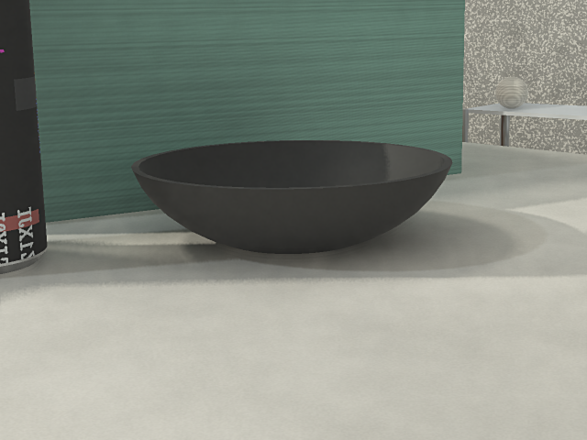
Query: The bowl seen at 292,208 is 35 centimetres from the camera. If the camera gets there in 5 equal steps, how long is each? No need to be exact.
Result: 7 centimetres
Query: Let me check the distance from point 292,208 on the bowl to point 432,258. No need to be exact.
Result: 6 centimetres
